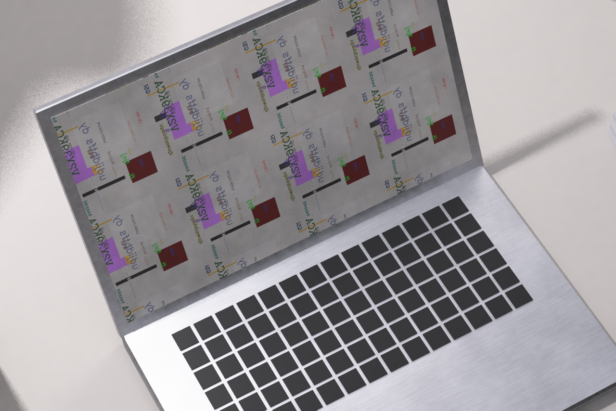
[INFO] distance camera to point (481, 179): 1.34 m
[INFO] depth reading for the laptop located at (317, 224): 1.3 m
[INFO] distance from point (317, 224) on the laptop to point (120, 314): 0.17 m
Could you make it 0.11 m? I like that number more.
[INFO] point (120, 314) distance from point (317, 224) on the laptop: 0.17 m
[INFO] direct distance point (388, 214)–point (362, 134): 0.08 m
